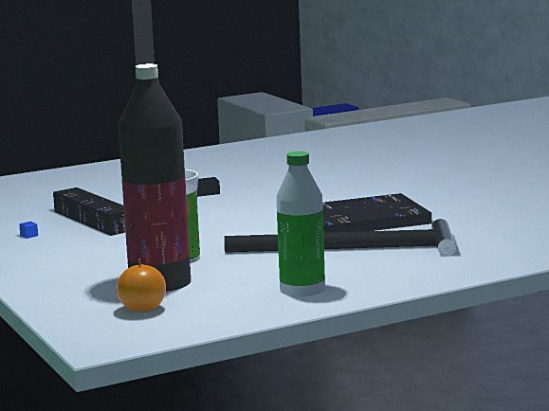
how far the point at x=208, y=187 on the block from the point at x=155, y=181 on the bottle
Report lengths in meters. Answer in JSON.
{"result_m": 0.55}

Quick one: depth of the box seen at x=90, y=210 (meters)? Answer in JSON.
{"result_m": 2.31}

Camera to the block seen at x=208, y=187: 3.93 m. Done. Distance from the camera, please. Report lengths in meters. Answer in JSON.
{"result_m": 3.93}

